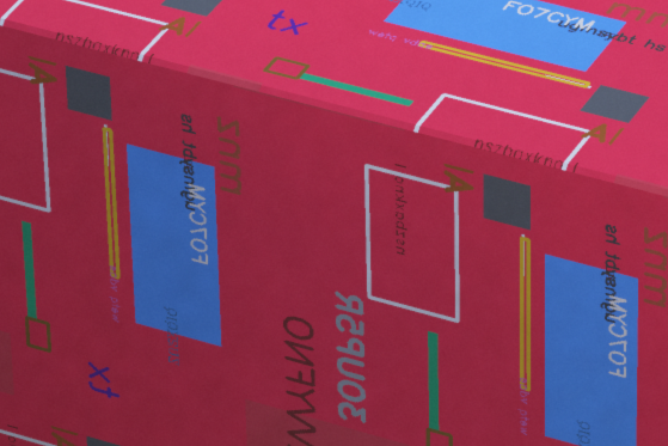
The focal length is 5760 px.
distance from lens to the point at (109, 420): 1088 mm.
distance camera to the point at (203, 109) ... 1036 mm
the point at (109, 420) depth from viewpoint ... 1088 mm
